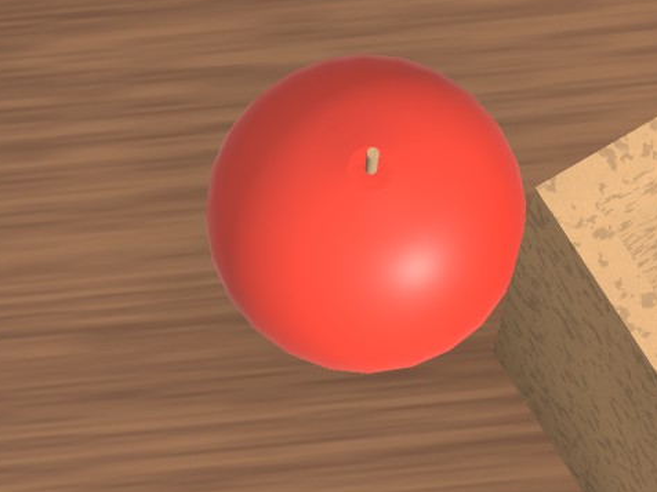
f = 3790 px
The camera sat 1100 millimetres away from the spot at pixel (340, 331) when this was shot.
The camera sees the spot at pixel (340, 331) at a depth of 1100 millimetres.
